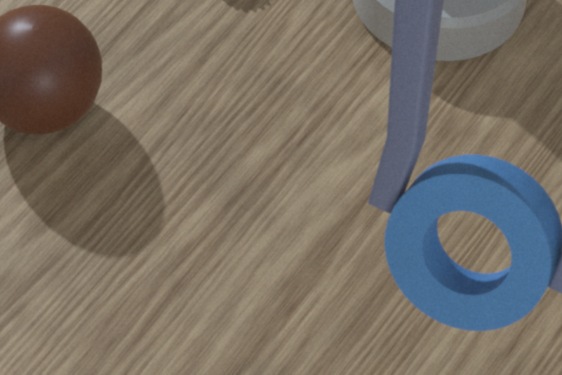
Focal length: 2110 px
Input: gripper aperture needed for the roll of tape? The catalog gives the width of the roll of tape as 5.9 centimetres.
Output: 5.9 centimetres
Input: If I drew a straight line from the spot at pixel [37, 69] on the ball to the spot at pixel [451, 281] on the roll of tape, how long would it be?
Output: Approx. 34.8 centimetres
